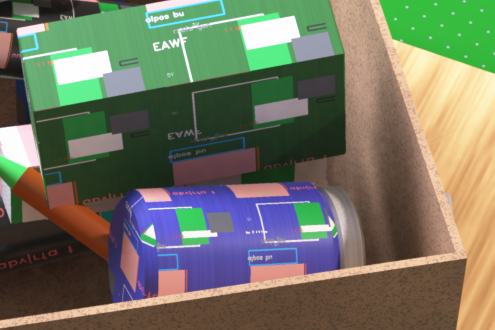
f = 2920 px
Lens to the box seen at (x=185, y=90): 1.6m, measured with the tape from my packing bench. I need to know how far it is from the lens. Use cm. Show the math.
Depth ≈ 160.0 cm (as stated)
Answer: 160.0 cm
